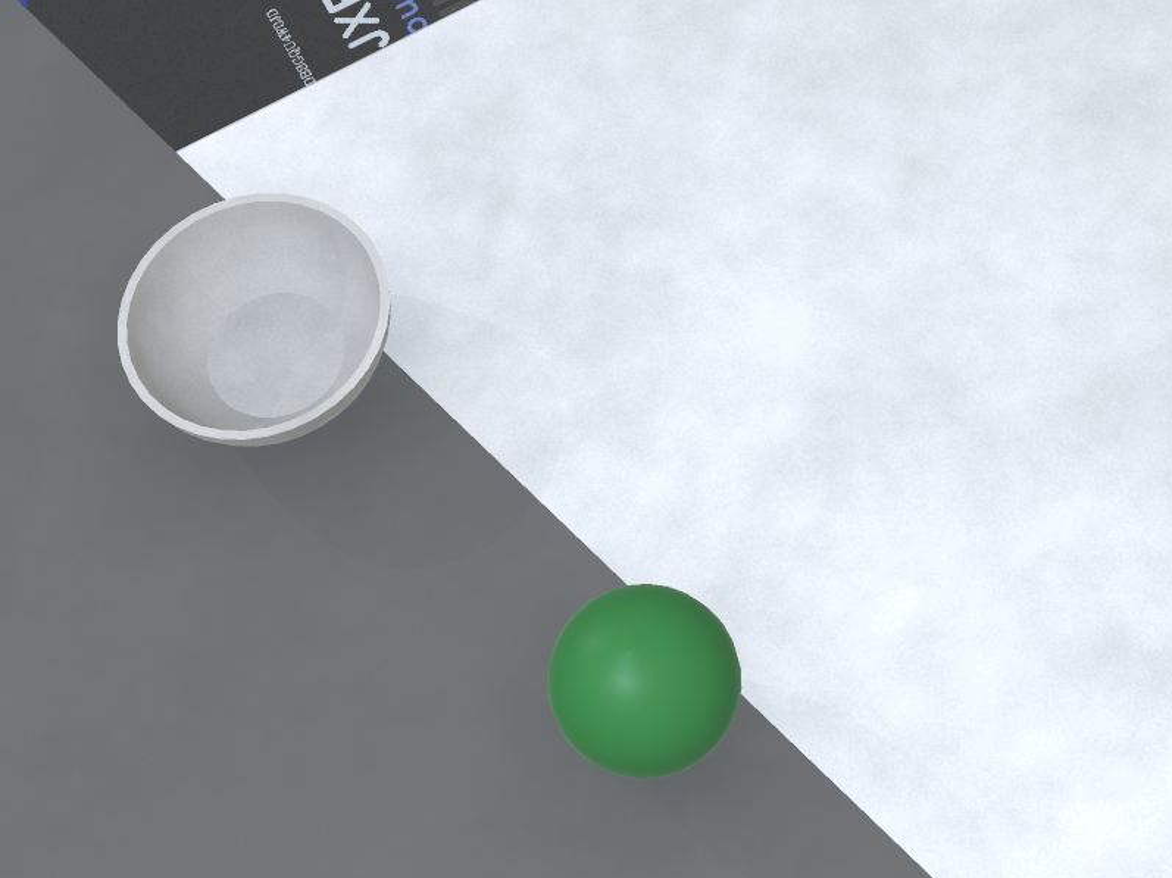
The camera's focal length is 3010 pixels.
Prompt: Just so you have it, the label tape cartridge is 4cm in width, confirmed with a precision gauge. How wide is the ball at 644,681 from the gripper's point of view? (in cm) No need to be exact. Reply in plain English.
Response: The width of the ball at 644,681 is 6cm.

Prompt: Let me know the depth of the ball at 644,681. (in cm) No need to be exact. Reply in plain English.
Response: The depth at the ball at 644,681 is 85cm.

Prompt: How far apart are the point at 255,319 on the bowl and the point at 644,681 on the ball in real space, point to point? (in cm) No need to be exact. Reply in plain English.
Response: The Euclidean distance from the point at 255,319 on the bowl to the point at 644,681 on the ball measures 21cm.

